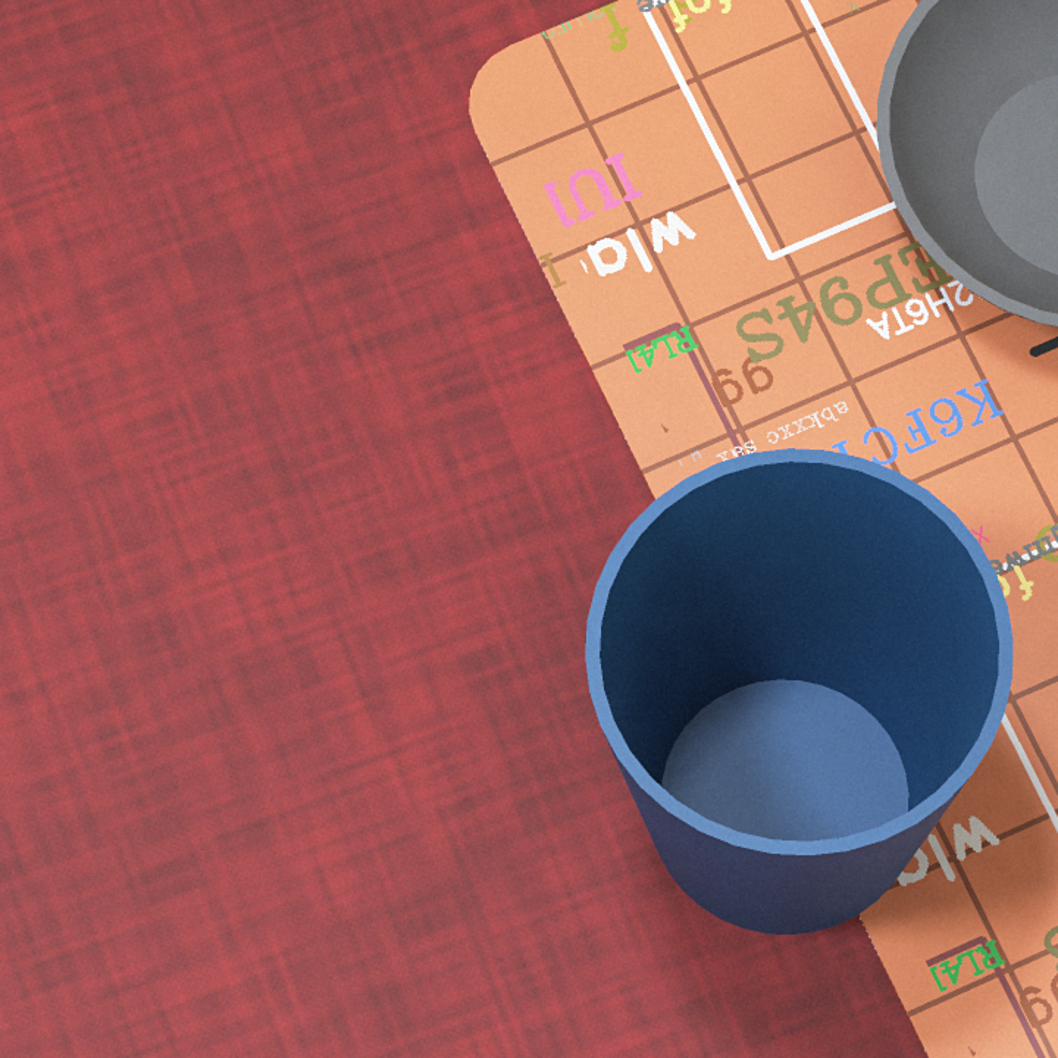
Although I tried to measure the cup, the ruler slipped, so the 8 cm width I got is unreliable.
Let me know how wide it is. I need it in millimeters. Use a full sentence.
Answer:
Measured across, the cup comes to 88 mm.
